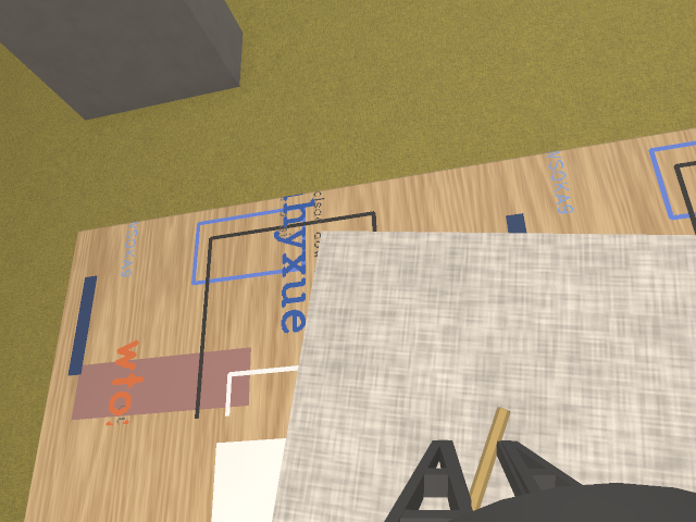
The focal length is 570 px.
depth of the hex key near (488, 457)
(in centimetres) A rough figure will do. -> about 30cm
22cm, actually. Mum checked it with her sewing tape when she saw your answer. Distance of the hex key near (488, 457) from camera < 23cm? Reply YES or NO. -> YES
